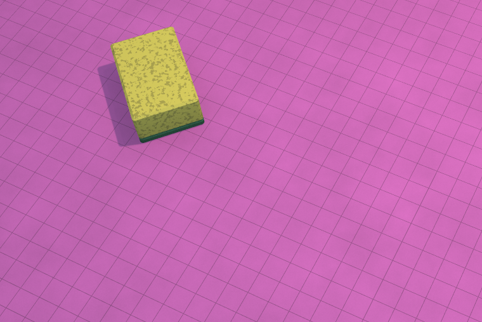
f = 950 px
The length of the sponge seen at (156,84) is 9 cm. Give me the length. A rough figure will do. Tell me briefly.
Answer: The longest visible dimension of the sponge seen at (156,84) is 9 cm.
